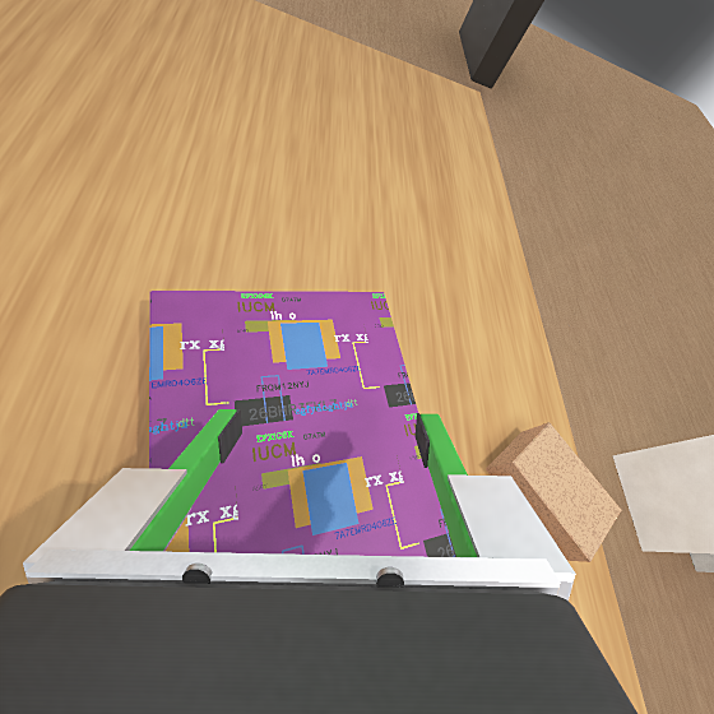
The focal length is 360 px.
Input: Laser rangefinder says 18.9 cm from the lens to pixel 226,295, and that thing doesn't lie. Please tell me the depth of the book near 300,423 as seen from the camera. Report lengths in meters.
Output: 0.172 meters
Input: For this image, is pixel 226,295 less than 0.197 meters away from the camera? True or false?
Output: True
